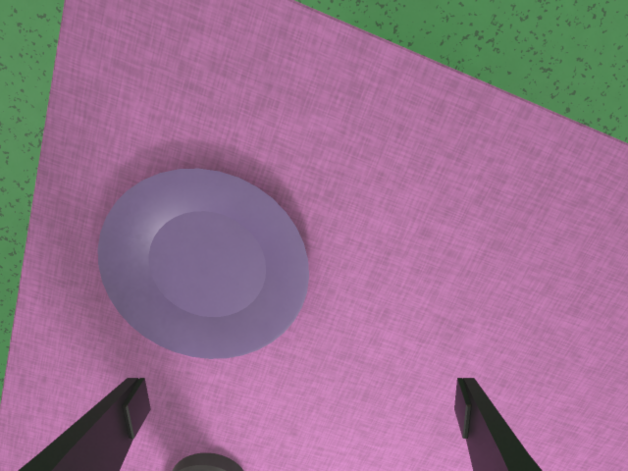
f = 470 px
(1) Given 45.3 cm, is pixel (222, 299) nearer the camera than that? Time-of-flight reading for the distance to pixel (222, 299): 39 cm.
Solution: yes
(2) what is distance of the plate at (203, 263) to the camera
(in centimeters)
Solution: roughly 37.9 cm
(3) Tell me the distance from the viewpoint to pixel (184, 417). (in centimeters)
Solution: roughly 44 cm
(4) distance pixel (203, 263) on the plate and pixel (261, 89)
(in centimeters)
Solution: roughly 14.1 cm
